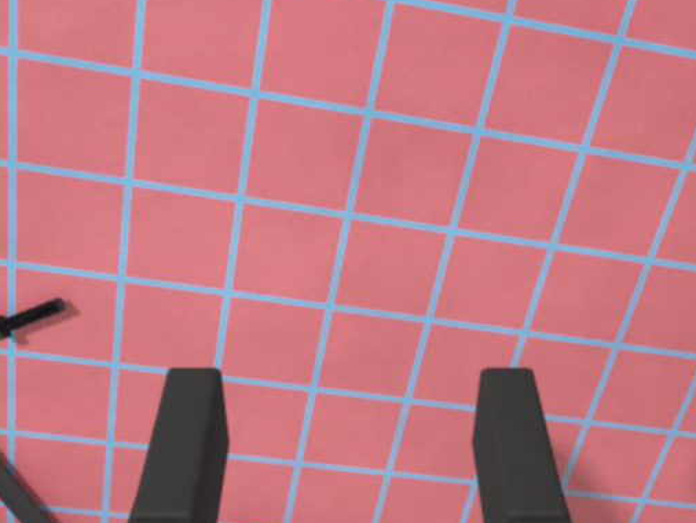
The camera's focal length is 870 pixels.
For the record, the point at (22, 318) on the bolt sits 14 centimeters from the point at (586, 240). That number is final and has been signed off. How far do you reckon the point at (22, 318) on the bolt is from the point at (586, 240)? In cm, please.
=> 14
